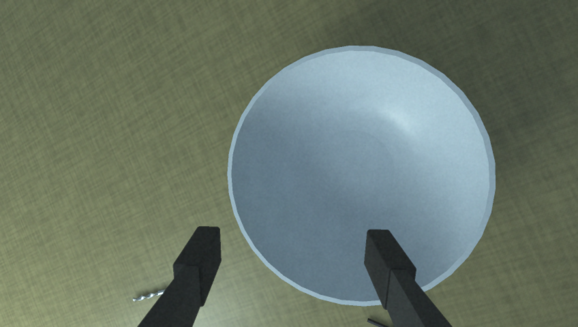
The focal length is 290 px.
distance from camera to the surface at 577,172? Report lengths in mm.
Depth: 189 millimetres.

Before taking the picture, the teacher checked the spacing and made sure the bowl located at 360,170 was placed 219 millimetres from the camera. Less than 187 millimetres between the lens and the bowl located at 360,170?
No

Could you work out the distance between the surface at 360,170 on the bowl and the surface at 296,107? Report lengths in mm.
It comes to 67 millimetres.

